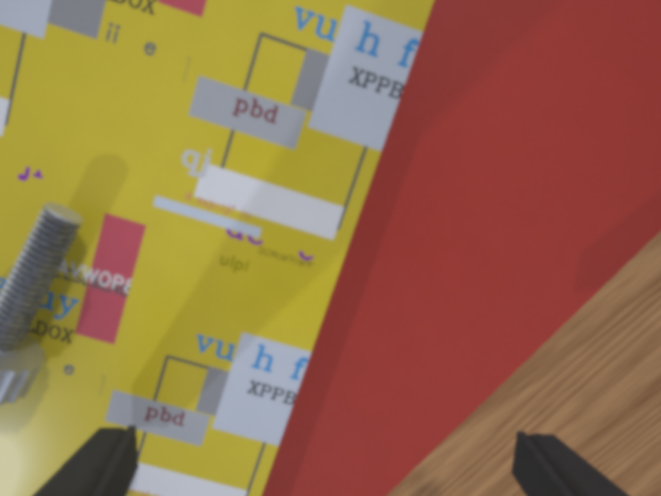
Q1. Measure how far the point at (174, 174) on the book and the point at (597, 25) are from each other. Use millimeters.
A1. Around 115 millimeters.

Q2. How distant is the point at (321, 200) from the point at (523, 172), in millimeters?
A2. About 66 millimeters.

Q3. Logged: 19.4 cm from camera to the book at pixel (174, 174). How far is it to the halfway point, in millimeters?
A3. It works out to 97 millimeters.

